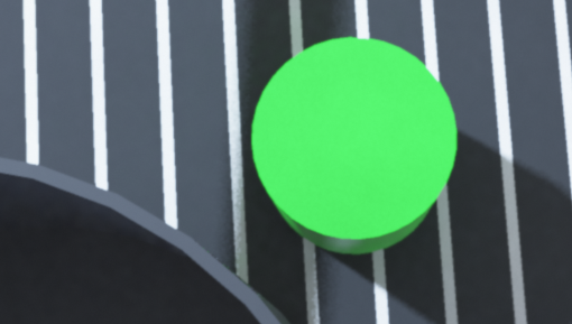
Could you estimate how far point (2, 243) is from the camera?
0.34 m.
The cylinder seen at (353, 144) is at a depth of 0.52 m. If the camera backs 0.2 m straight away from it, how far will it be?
0.72 m.
